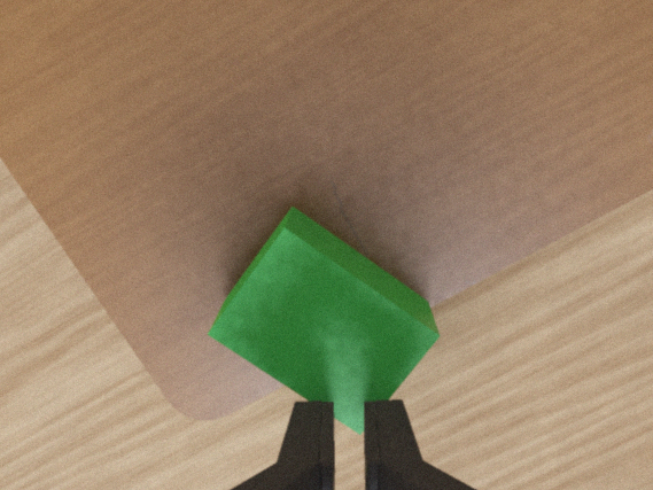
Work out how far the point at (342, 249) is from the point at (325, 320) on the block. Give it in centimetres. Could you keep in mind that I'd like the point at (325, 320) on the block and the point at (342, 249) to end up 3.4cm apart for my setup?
Around 2cm

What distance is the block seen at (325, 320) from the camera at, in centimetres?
Around 15.4cm

